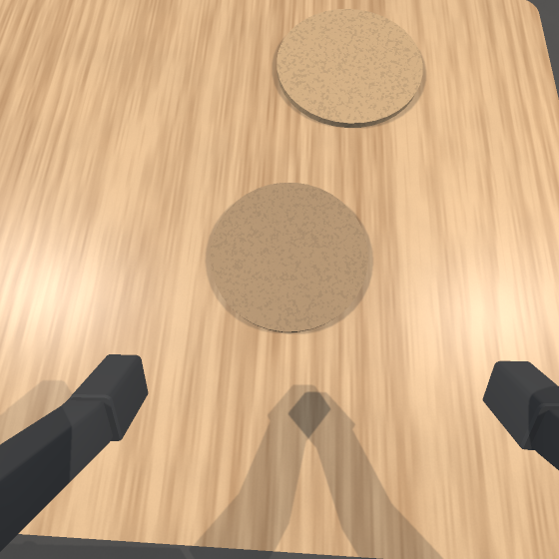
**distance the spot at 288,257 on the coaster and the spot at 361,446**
Close to 10.1 cm.

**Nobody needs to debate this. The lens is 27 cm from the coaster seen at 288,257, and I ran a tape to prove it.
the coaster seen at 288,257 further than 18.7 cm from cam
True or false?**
true

